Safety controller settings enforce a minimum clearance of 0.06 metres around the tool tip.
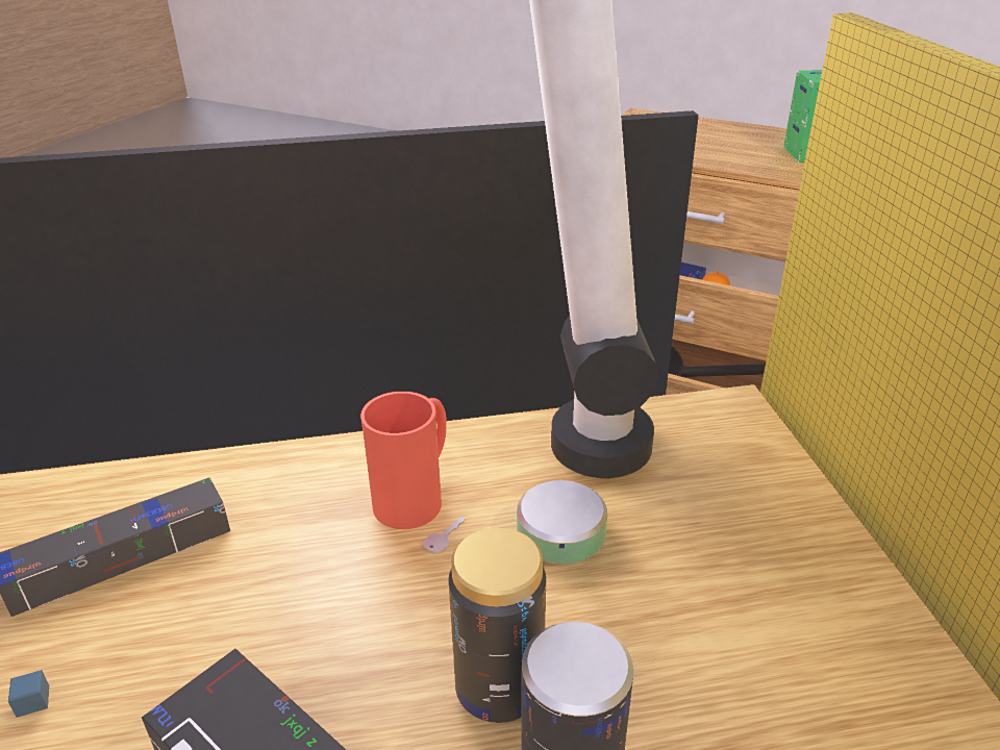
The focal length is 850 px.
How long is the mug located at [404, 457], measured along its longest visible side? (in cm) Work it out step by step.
Depth ≈ 81.7 cm
Opposite edges: (400, 392), (417, 526)
Span in the image = sqrt((417 - 400)^2 + (526 - 392)^2) = 135 px
Real span = depth * span in the image / focal length = 81.7 * 135 / 850 = 13.0 cm
